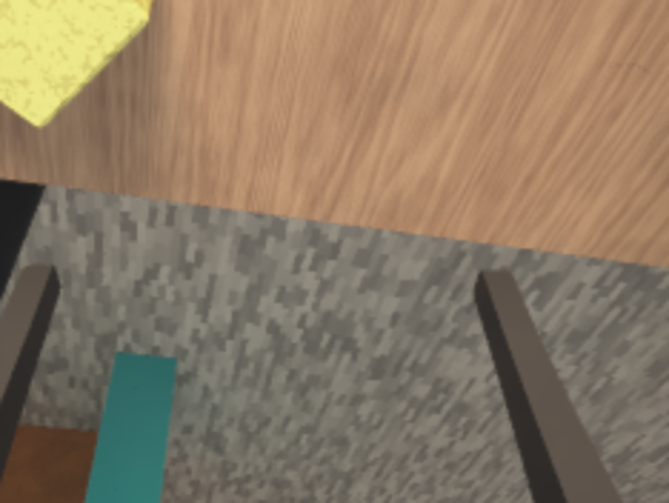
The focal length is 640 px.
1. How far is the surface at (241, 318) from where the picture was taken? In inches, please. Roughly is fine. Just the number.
66
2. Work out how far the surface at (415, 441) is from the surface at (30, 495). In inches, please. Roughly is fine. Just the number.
49
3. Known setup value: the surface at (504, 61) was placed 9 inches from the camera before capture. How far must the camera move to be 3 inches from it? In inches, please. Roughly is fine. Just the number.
6
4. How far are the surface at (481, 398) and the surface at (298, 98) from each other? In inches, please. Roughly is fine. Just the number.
72
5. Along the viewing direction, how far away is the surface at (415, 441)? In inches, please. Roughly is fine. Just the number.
83
